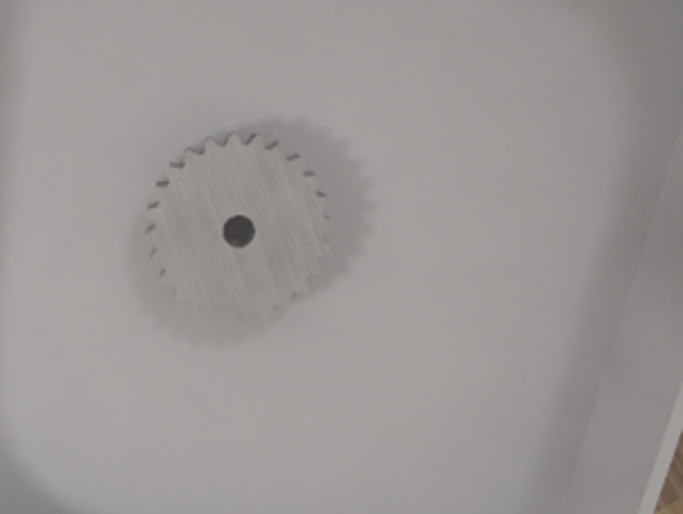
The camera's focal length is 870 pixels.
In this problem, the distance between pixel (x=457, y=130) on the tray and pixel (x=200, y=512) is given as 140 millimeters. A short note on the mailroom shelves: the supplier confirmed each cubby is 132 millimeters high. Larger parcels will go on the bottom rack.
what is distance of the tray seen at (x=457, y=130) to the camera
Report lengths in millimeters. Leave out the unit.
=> 259
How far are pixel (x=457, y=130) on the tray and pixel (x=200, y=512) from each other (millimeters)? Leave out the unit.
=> 140
